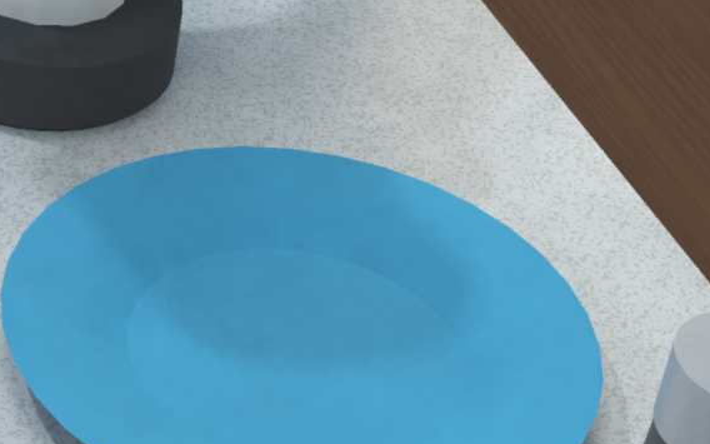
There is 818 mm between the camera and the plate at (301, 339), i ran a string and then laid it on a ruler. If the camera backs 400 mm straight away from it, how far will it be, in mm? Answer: 1218 mm
